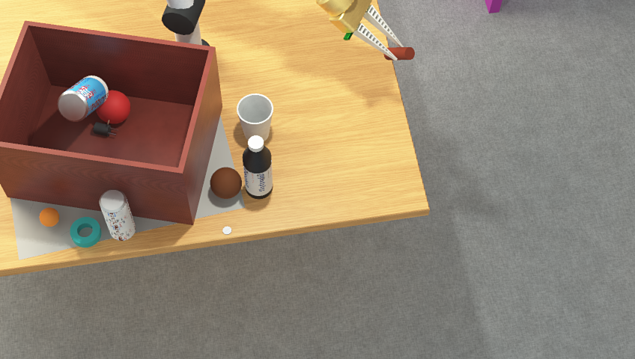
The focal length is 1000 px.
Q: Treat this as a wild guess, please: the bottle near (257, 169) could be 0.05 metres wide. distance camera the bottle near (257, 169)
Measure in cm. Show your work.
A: Actual size ≈ 5.6 cm
Edges: (243, 167), (271, 166)
Apparent size = √((271 - 243)² + (167 - 166)²) = 28 px
Depth = focal length × actual size / apparent size = 1000 × 5.6 / 28 = 200.0 cm
